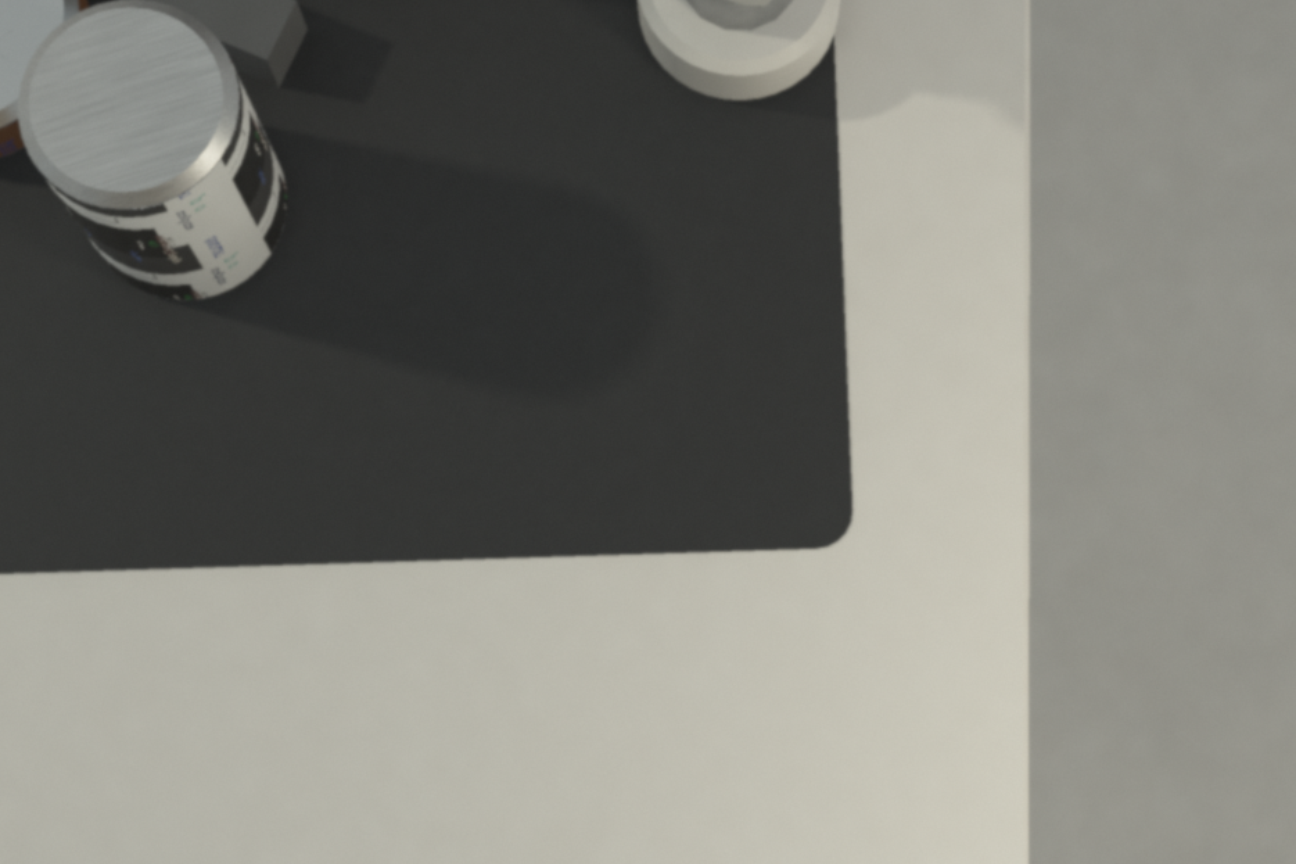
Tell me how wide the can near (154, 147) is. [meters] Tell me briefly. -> Looks like 0.063m.
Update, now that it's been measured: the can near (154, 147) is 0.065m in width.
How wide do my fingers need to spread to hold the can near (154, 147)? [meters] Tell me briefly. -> 0.065m
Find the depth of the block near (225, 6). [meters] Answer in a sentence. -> The camera is 1.103m from the block near (225, 6).
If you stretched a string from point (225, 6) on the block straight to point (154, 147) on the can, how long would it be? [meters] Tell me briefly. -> Straight line: 0.123m.
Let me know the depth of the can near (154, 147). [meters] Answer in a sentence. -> It's 0.992m away.
